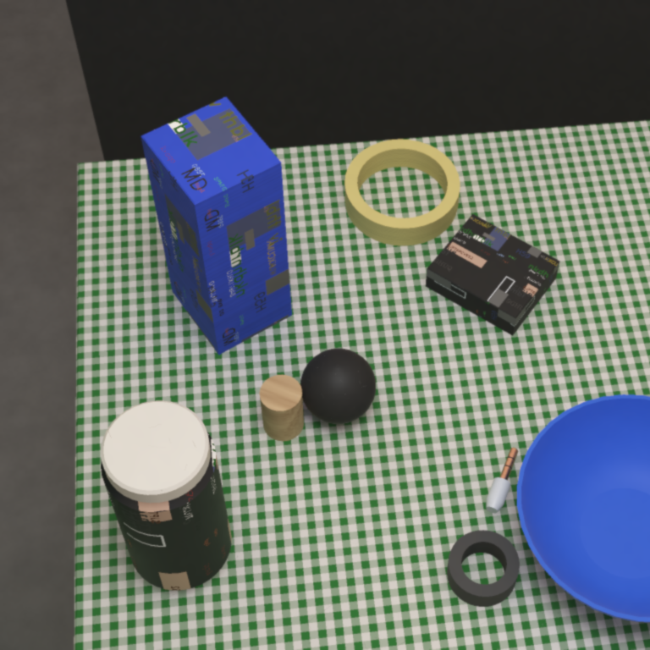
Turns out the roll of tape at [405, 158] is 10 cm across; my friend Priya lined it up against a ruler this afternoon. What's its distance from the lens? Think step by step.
Actual size = 10.0 cm (as stated)
Edges: (344, 192), (459, 192)
Apparent size = 459 - 344 = 115 px
Focal length ≈ 1290 px
Depth = focal length · actual size / apparent size = 1290 · 10.0 / 115 = 112.2 cm
